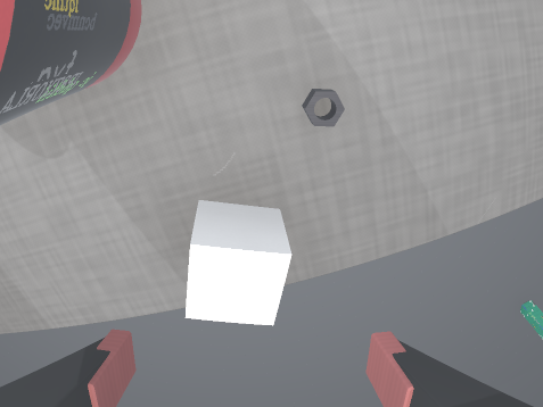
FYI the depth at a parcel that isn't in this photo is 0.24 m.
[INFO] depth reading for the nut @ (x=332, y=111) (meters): 0.13
